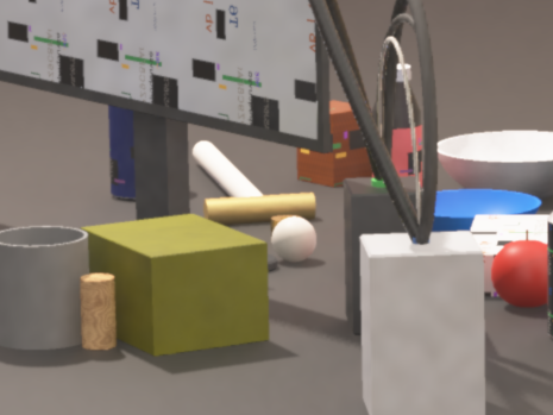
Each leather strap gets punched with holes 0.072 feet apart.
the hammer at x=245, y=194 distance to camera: 13 feet
